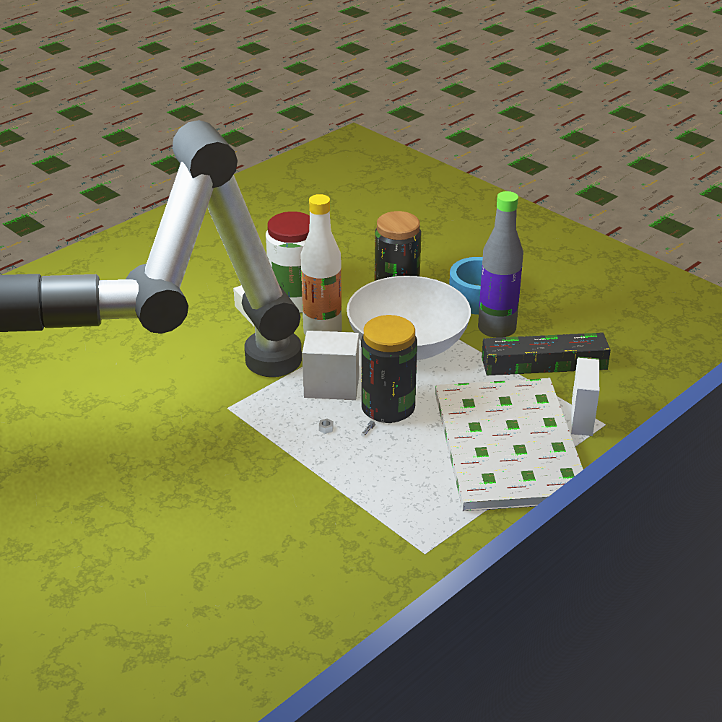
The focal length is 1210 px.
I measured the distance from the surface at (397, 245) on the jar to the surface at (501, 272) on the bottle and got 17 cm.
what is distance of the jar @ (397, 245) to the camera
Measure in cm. 179
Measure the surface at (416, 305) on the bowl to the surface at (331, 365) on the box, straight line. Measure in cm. 24
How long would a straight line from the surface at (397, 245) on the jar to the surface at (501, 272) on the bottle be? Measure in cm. 17
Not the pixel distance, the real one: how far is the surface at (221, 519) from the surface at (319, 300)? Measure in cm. 40
